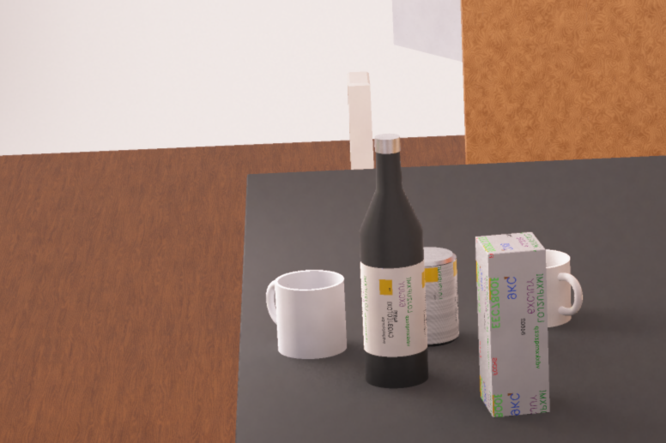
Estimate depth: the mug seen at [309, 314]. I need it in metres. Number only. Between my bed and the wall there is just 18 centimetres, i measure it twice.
3.79
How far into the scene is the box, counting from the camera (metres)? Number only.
3.55
